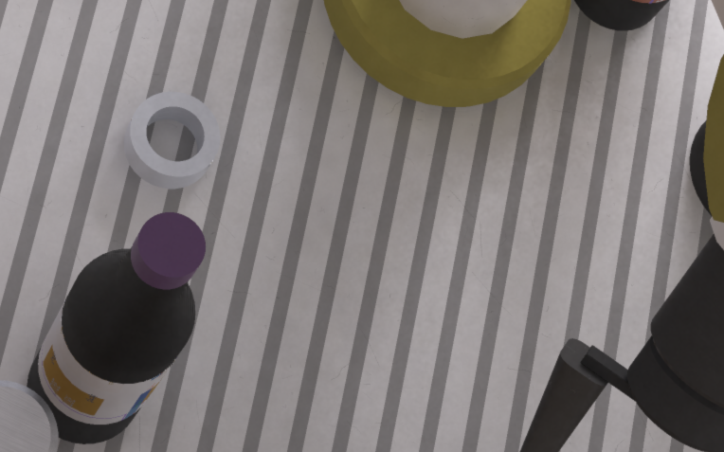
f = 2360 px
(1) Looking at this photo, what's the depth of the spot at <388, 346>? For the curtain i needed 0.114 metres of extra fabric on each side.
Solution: I'd estimate 1.288 metres.
